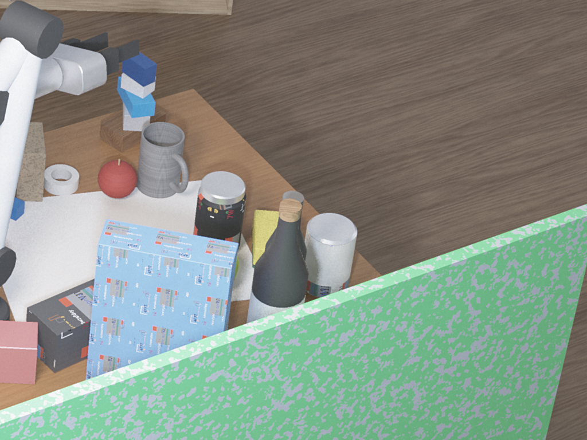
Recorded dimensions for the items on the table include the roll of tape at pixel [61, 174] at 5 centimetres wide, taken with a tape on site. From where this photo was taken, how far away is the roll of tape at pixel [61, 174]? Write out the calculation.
Real size ≈ 5.0 cm (from the question)
Edges: (44, 179), (78, 179)
Size in the image = 78 − 44 = 34 px
Focal length ≈ 2640 px
Distance from the camera = focal length × real size / size in the image = 2640 × 5.0 / 34 = 388.2 cm
